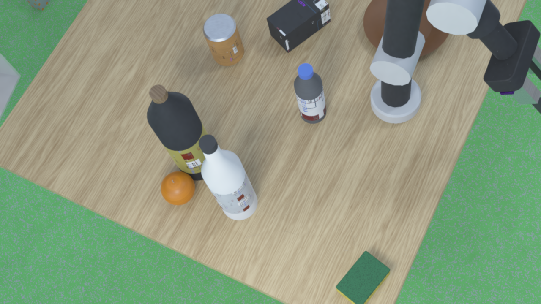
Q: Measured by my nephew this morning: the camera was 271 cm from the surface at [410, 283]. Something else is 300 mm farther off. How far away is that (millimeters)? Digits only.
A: 3010
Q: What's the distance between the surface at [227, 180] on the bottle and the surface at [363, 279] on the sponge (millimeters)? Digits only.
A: 428
